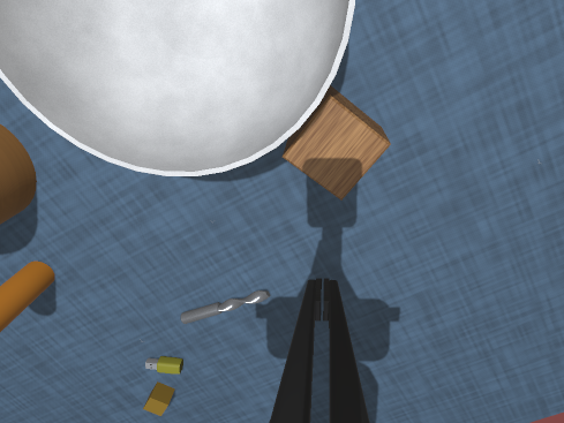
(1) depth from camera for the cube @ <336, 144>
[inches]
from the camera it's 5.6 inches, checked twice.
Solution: 5.6 inches
